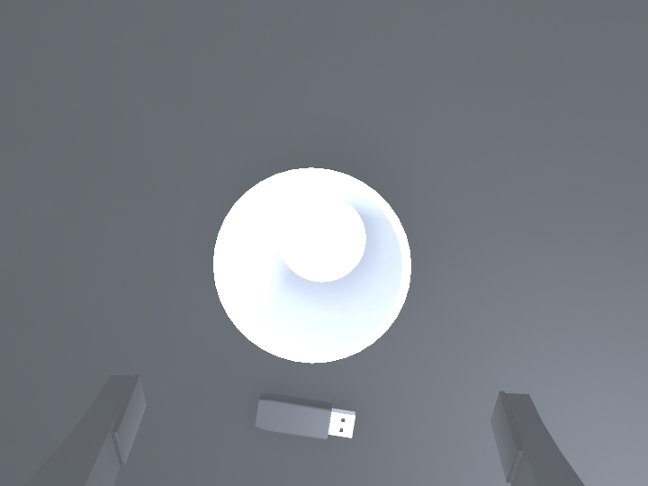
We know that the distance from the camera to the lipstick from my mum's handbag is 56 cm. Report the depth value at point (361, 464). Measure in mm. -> 289
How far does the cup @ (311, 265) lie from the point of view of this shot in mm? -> 271
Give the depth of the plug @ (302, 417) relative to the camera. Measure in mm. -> 277
